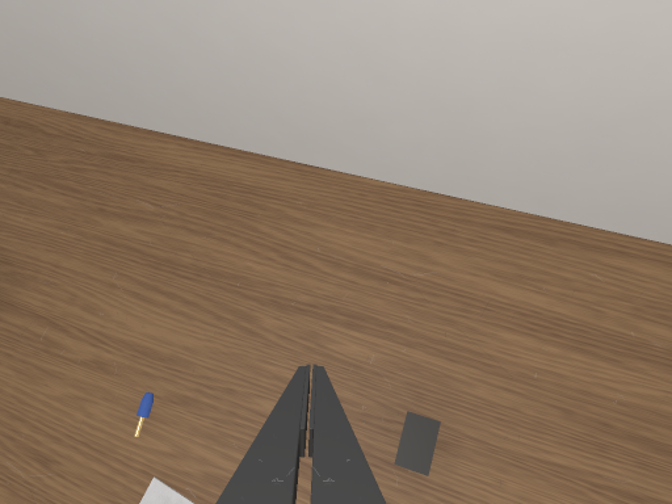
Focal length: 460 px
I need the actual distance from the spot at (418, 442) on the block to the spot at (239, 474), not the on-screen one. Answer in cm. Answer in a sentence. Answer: The distance from the spot at (418, 442) on the block to the spot at (239, 474) is 30.9 cm.
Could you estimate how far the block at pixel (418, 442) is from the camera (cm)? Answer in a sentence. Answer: Seen from the camera, the block at pixel (418, 442) lies at a depth of 37.3 cm.
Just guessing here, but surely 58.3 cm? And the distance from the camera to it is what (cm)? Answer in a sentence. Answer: The camera depth at the block at pixel (418, 442) is 37.3 cm.
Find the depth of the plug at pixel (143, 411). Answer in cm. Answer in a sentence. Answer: Seen from the camera, the plug at pixel (143, 411) lies at a depth of 42.5 cm.
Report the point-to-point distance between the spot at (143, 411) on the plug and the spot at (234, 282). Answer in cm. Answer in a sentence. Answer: The Euclidean distance from the spot at (143, 411) on the plug to the spot at (234, 282) measures 14.3 cm.
